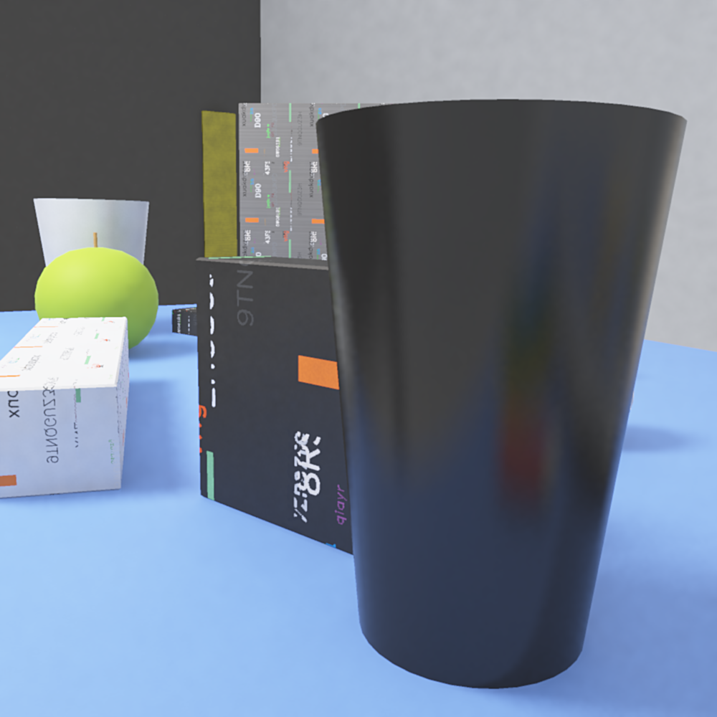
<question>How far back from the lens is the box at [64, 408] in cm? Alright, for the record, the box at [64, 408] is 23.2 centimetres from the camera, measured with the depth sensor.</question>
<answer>23.2 centimetres.</answer>
